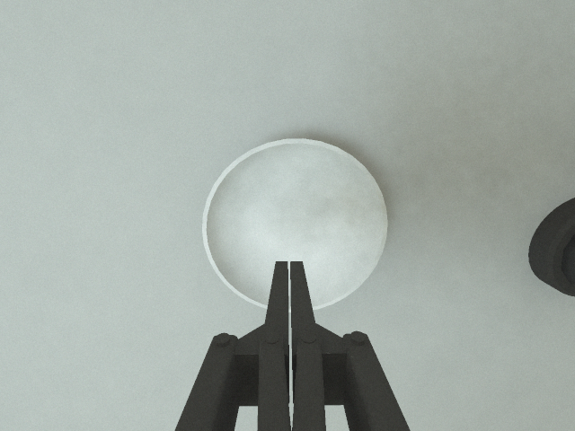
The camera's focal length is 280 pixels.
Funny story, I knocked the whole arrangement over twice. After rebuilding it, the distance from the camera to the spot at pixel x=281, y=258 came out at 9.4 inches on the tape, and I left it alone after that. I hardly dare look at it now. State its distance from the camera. 9.4 inches
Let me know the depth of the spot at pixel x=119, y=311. about 10 inches
